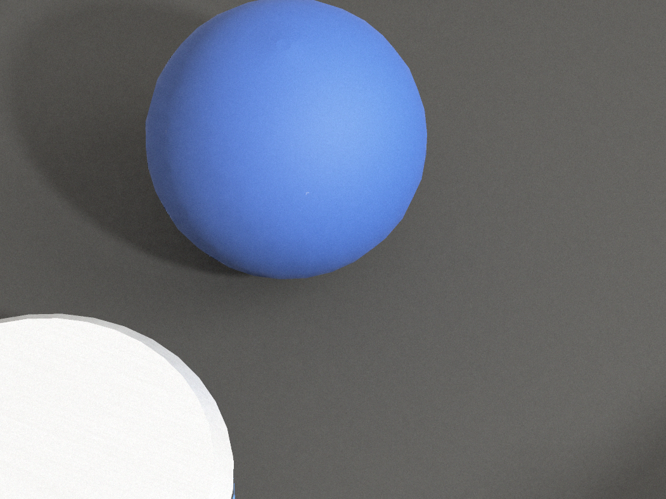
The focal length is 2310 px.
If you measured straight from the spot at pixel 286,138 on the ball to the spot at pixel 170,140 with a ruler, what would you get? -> 3 centimetres
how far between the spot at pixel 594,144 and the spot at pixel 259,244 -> 10.8 centimetres
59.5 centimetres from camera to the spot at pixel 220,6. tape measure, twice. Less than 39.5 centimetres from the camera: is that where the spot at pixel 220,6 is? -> nope
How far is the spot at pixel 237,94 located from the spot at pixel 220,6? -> 10.2 centimetres
